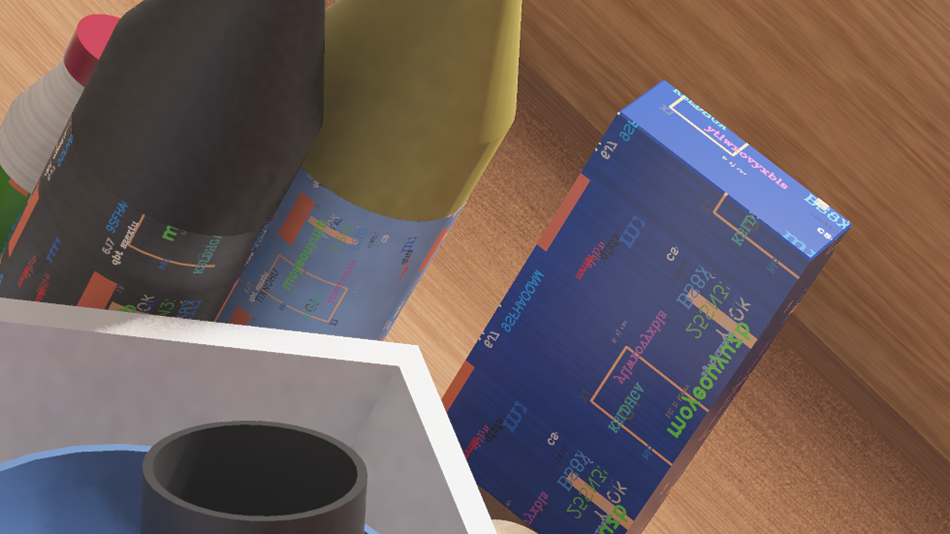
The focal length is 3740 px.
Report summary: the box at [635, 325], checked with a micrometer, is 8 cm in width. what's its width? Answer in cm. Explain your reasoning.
Physical span ≈ 8.0 cm, as given
So the width is 8.0 cm.
